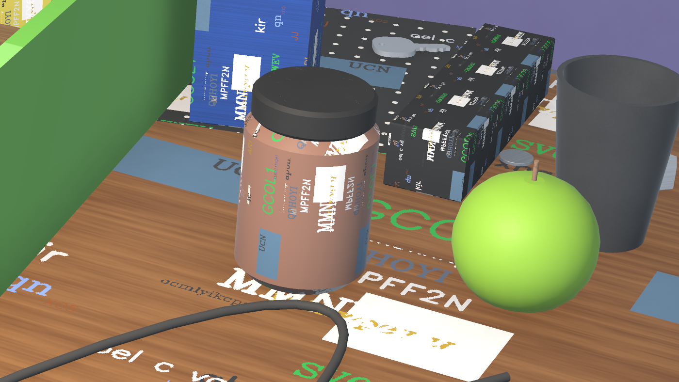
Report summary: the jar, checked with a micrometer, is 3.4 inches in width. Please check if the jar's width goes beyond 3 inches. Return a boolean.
True
